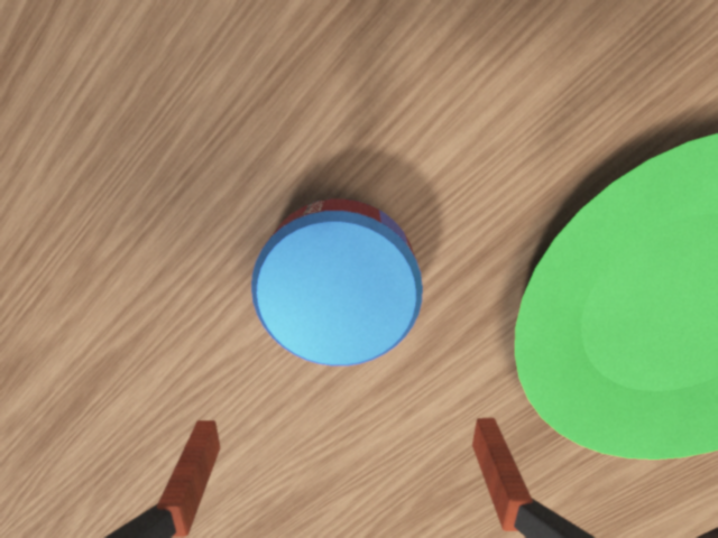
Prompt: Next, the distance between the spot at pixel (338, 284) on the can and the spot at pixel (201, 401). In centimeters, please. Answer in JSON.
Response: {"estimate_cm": 14.4}

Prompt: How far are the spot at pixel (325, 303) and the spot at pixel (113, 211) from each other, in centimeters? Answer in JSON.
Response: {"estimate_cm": 12.7}

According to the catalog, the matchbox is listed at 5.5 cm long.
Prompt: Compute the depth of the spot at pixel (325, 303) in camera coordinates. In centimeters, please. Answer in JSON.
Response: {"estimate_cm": 18.8}

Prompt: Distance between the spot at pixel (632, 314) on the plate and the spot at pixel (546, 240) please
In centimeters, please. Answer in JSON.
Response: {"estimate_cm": 7.1}

